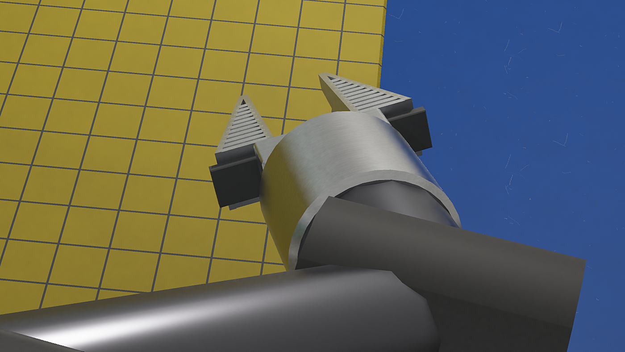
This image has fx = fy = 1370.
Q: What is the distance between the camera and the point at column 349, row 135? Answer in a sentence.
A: The depth of the point at column 349, row 135 is 56.9 cm.
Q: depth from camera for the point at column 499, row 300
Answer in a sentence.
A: The depth at the point at column 499, row 300 is 44.4 cm.
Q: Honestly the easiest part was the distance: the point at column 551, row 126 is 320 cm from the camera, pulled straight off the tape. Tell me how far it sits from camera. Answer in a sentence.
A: The camera sees the point at column 551, row 126 at a depth of 320 cm.
